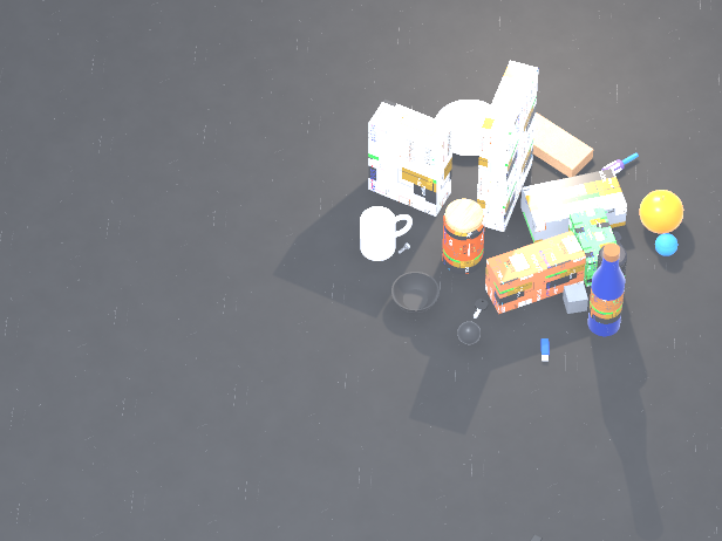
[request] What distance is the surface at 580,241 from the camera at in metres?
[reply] Depth: 5.47 m.
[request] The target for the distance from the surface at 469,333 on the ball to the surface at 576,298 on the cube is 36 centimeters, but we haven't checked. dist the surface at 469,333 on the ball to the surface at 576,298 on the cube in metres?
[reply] Around 0.21 m, point to point.
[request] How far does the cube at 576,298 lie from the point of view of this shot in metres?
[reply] Roughly 5.44 m from the viewpoint.
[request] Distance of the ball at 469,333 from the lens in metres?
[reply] It's 5.39 m away.
